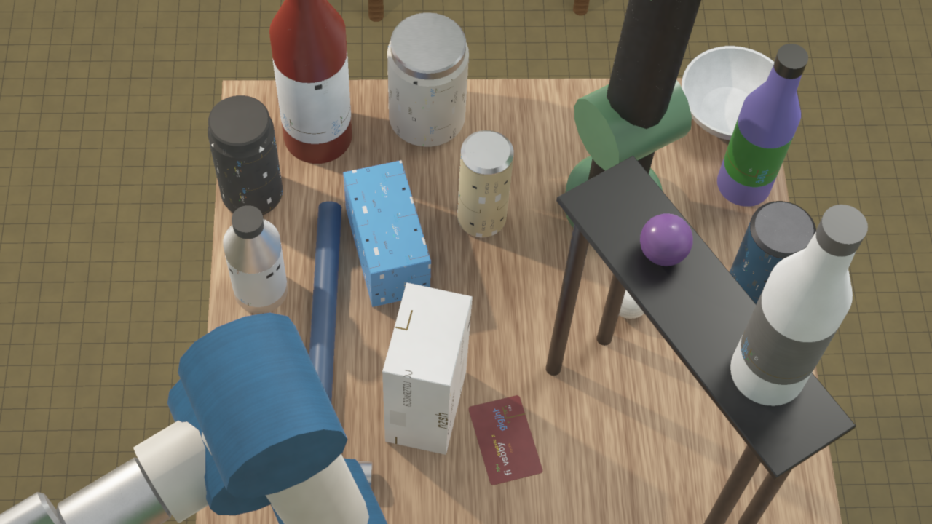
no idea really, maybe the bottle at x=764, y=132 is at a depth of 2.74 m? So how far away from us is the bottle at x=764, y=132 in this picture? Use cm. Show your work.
Actual size ~ 5.8 cm
Opposite edges: (739, 113), (793, 135)
Apparent size = sqrt((793 - 739)**2 + (135 - 113)**2) = 58 px
Focal length ~ 1440 px
Depth = focal length * actual size / apparent size = 1440 * 5.8 / 58 = 144.0 cm
